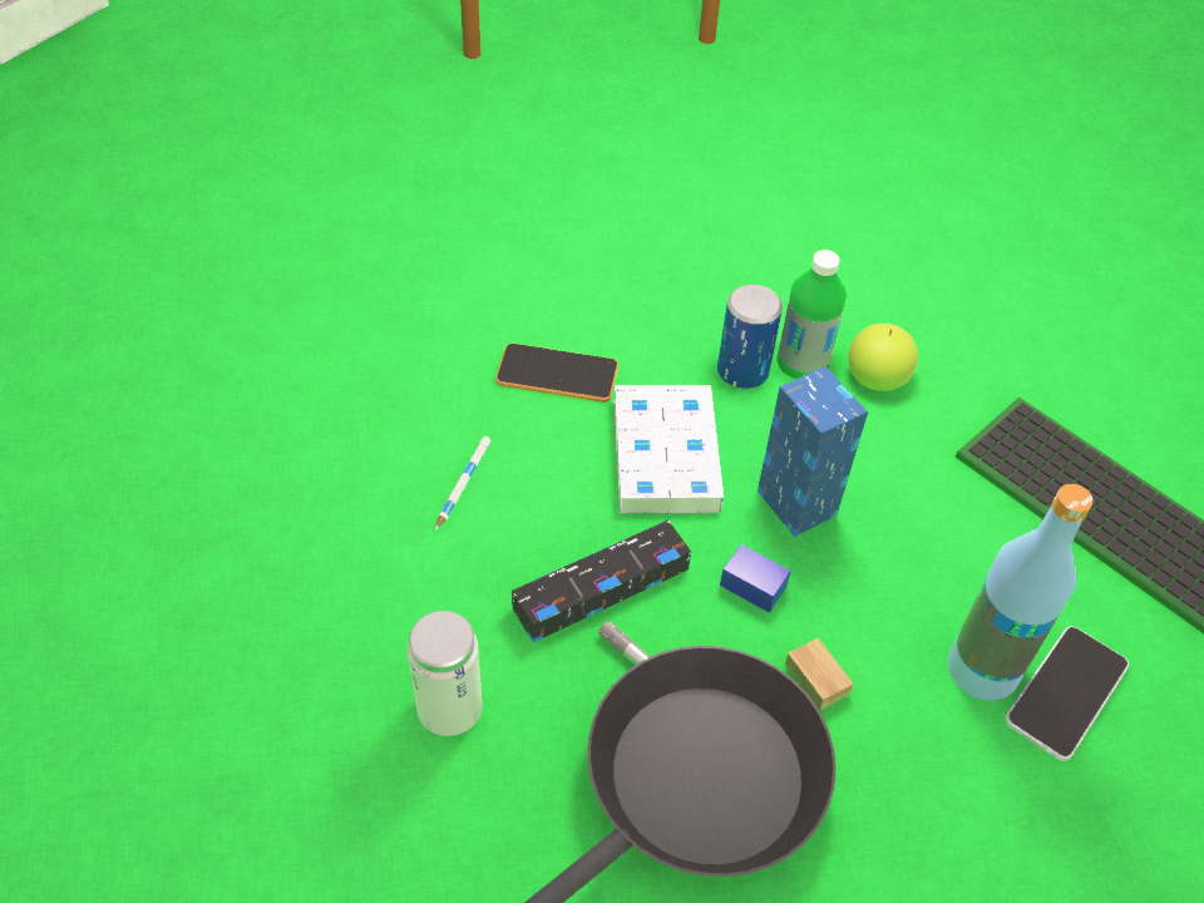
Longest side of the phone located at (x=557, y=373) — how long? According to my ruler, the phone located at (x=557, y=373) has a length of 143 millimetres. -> 143 millimetres.
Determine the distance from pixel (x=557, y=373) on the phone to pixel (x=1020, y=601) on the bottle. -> 642 millimetres.
